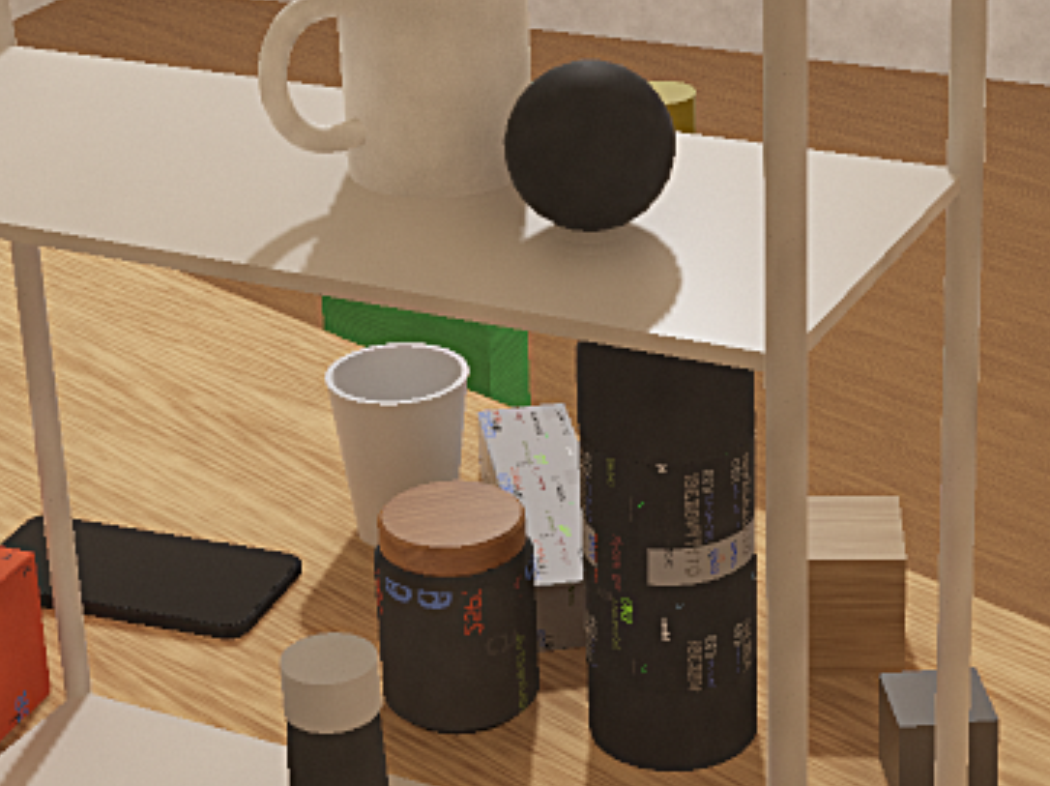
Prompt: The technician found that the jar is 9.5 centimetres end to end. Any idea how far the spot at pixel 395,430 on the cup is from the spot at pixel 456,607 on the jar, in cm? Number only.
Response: 14.7

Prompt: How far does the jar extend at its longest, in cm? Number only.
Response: 9.5

